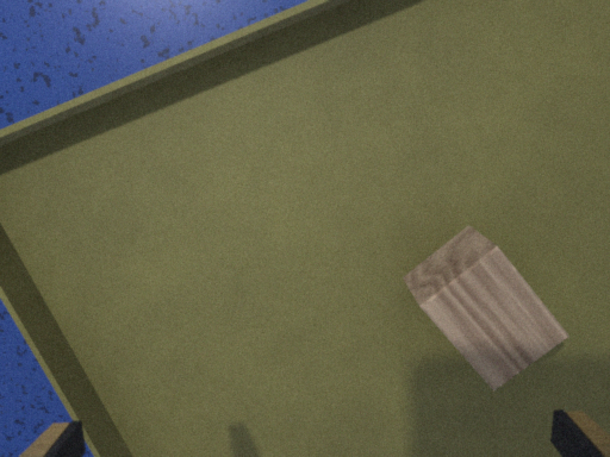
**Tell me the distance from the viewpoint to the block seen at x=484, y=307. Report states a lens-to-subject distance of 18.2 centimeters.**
18.2 centimeters

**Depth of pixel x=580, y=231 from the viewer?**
20.9 centimeters

